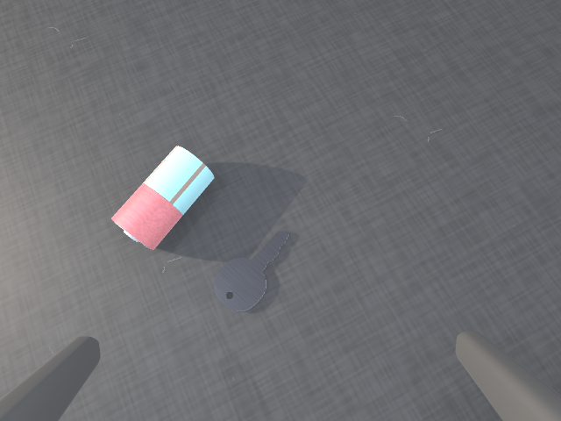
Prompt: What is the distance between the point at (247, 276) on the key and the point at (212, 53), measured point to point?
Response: 146 mm

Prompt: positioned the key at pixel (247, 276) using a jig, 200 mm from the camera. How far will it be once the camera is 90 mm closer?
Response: 110 mm

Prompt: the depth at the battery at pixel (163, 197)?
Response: 192 mm

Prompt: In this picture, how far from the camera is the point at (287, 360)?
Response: 189 mm

